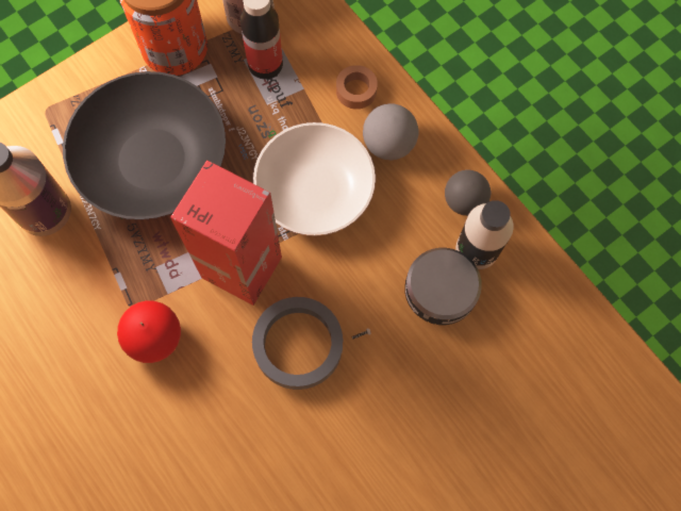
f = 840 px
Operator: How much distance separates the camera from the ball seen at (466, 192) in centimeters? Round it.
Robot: ~97 cm
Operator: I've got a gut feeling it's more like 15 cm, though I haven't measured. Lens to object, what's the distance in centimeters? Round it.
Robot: ~97 cm
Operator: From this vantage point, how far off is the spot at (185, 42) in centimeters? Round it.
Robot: ~100 cm
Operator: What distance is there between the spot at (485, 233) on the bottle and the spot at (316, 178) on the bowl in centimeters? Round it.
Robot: ~23 cm
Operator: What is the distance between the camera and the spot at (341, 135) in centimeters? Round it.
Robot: ~101 cm
